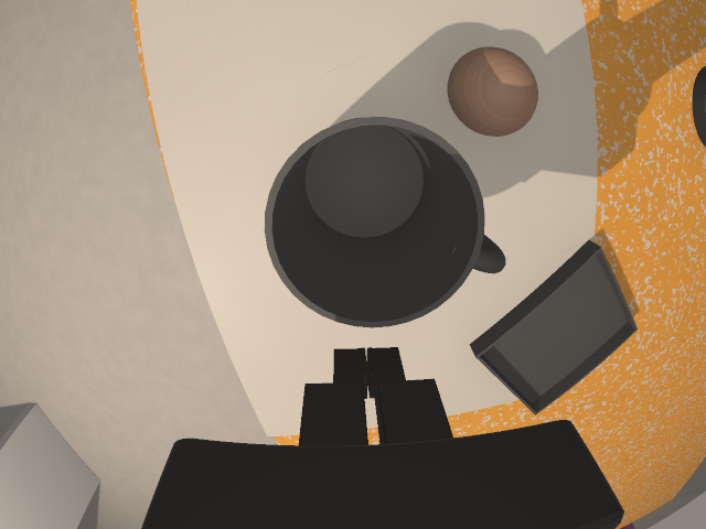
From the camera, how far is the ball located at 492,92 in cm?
~16.4 cm.
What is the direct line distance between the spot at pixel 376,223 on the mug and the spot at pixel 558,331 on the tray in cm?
~20.1 cm.
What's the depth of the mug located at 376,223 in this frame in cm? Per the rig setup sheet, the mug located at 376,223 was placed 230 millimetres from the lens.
23 cm.
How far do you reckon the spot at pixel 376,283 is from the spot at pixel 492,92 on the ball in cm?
~11.3 cm.
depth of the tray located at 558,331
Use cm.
~27 cm.
